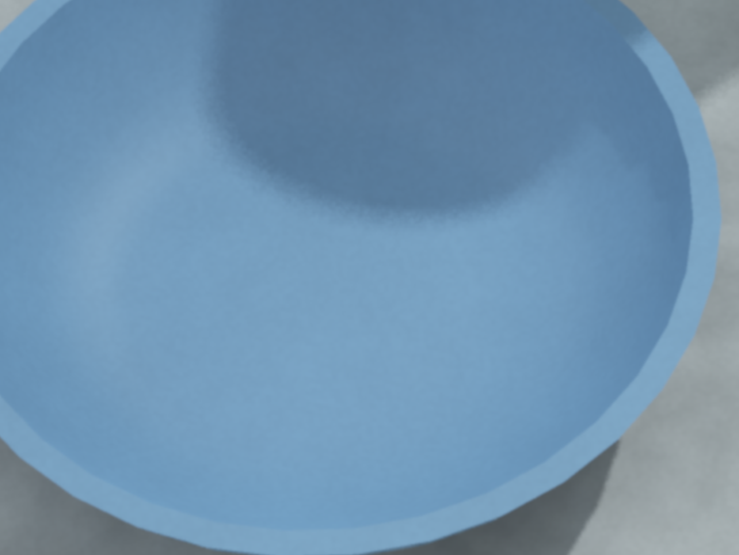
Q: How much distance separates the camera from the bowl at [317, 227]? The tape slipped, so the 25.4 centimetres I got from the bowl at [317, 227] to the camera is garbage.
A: Close to 35 centimetres.
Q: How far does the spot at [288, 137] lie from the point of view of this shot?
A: Roughly 35.8 centimetres.
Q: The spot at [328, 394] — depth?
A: Looks like 33.8 centimetres.
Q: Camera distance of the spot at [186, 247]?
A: Roughly 34.9 centimetres.
